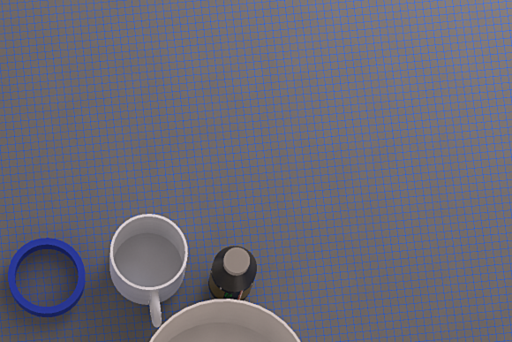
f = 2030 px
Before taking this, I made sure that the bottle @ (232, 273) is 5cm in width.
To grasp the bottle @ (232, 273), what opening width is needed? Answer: 5cm
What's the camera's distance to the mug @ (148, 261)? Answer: 244cm
